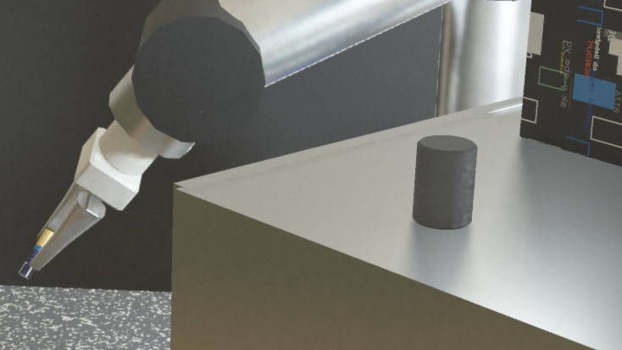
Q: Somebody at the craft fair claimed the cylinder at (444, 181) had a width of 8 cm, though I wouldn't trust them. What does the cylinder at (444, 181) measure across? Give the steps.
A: Depth ≈ 67.0 cm
Opposite edges: (414, 180), (474, 184)
Size in the image = √((474 − 414)² + (184 − 180)²) = 60 px
Focal length ≈ 1580 px
Actual size = depth × size in the image / focal length = 67.0 × 60 / 1580 = 2.5 cm
